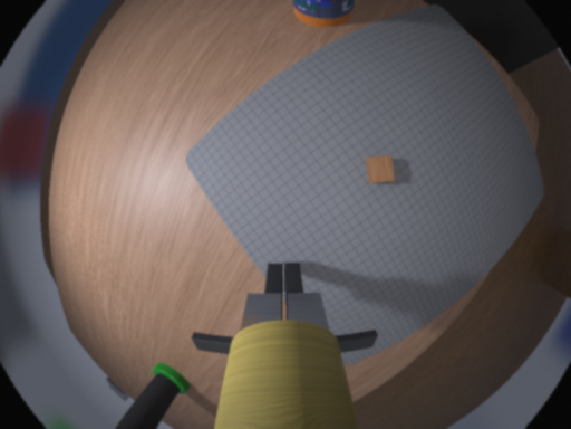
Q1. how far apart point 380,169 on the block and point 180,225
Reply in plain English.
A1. From point 380,169 on the block to point 180,225 it is 218 mm.

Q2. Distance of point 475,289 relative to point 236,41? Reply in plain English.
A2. Measured point to point, point 236,41 and point 475,289 are 431 mm apart.

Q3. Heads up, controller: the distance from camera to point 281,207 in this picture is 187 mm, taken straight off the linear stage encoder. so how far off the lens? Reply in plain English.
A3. The camera is separated from point 281,207 by 187 mm.

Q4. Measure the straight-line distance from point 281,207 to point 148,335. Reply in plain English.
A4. As the crow flies, point 281,207 to point 148,335 is 360 mm.

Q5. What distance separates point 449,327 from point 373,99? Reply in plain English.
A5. Straight-line distance, point 449,327 to point 373,99: 1653 mm.

